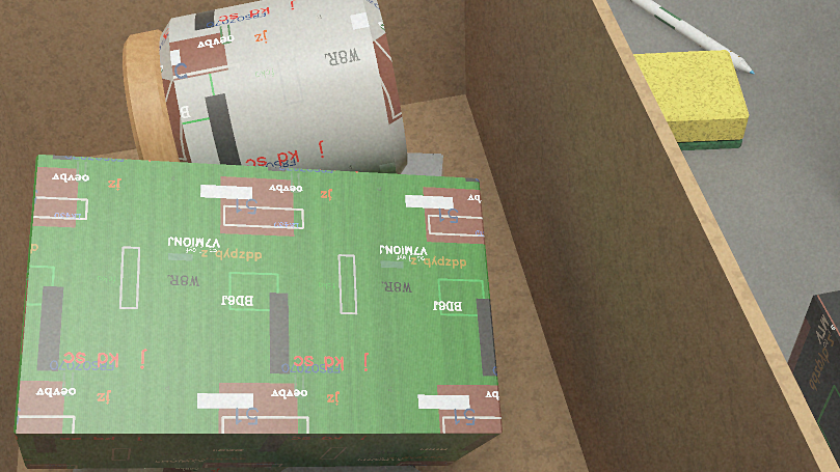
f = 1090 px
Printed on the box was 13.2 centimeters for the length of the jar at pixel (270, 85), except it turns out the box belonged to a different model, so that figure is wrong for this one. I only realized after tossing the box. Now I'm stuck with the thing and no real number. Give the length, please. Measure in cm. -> 10.2 cm
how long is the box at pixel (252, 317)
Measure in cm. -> 16.4 cm
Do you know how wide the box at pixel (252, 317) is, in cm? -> 11.3 cm
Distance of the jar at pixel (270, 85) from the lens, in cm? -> 41.3 cm
